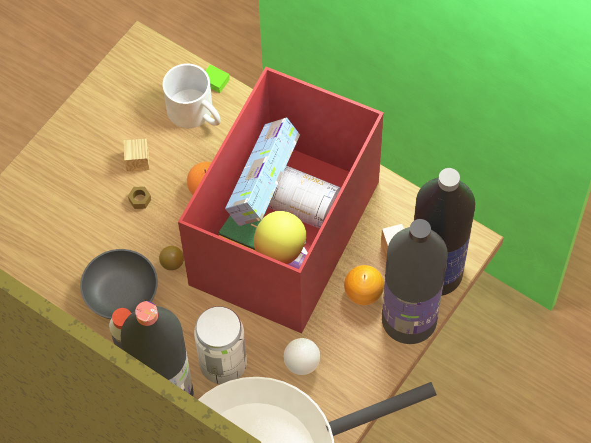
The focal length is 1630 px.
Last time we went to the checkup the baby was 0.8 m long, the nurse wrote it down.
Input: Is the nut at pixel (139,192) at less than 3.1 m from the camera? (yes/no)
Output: Yes.
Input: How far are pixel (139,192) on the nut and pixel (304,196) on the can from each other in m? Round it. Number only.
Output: 0.3
